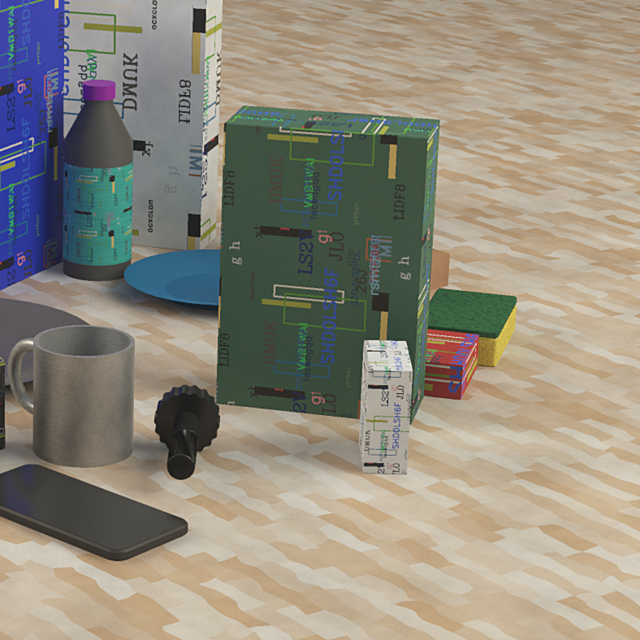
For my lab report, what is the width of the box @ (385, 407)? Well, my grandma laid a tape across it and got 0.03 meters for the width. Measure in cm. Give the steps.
Physical span = 3.0 cm (given)
So the width is 3.0 cm.
